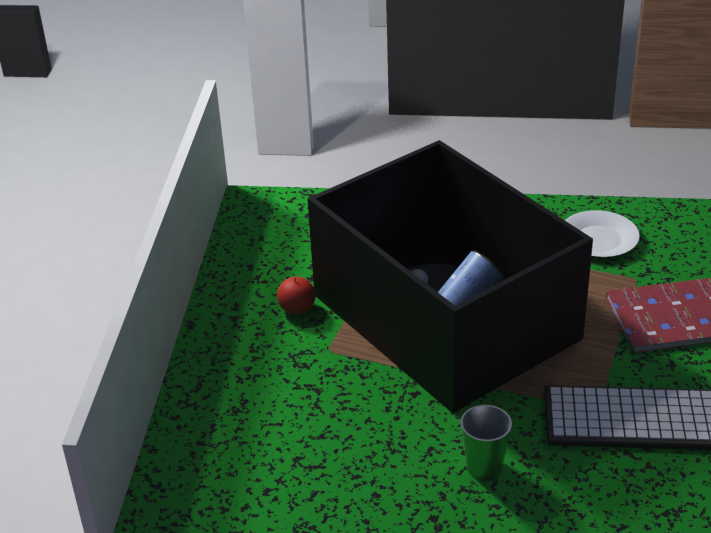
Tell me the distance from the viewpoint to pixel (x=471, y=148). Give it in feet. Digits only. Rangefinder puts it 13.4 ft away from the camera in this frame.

13.4

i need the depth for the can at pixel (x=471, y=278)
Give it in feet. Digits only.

7.3

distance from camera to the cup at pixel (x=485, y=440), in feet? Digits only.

6.3

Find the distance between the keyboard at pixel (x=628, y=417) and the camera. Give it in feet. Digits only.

6.7

